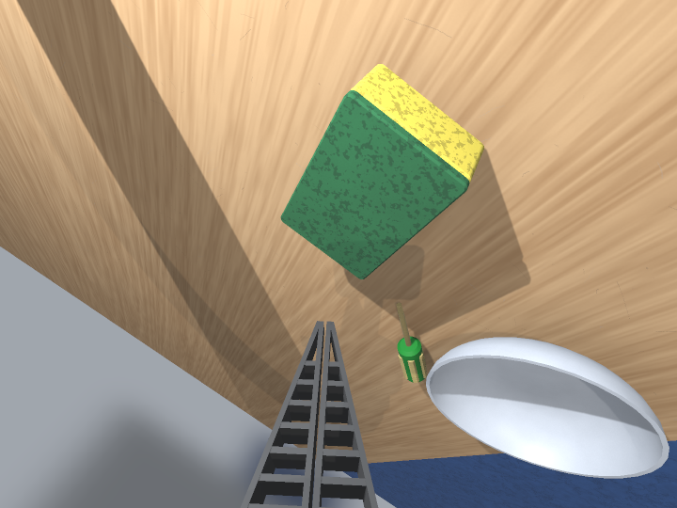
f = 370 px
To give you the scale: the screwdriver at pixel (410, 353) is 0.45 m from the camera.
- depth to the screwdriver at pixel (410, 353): 0.45 m.
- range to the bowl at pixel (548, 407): 0.43 m.
